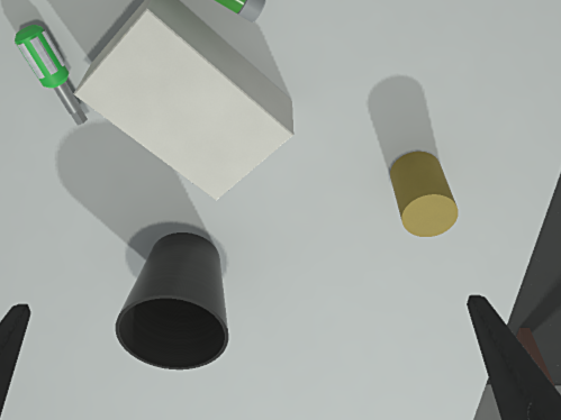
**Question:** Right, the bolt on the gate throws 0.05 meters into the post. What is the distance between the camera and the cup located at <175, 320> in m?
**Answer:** 0.503

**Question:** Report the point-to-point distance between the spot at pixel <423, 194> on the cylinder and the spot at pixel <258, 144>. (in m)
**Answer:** 0.118

